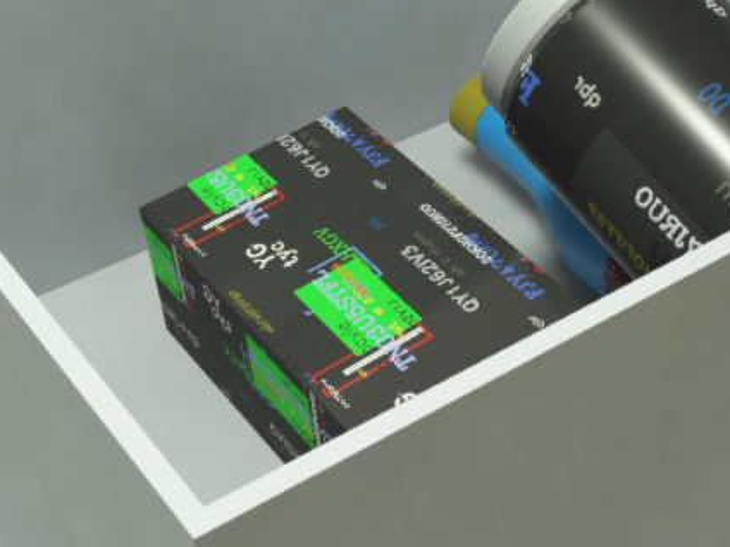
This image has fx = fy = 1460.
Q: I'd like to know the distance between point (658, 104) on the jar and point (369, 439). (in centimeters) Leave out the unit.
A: 23.4
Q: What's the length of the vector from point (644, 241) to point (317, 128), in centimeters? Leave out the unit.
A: 15.4
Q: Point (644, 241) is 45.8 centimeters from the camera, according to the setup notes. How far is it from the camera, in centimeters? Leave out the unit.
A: 45.8
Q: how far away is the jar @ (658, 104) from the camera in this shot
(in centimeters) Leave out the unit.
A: 45.1
